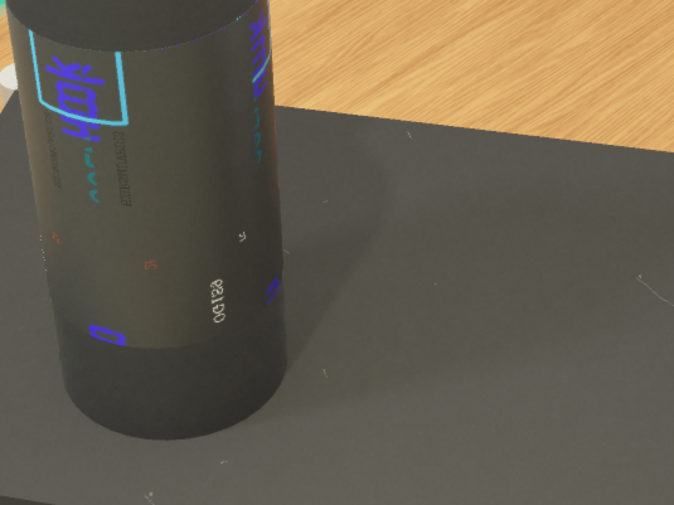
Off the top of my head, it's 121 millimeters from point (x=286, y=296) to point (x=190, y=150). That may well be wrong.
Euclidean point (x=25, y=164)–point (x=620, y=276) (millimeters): 228
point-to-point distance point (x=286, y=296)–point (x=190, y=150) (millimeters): 133
